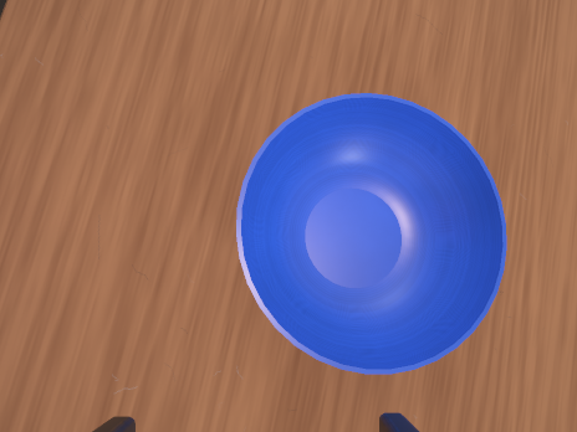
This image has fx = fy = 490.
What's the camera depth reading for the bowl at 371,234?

about 367 mm

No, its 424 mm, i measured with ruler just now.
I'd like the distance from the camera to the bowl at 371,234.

424 mm

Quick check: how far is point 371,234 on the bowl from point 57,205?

about 255 mm

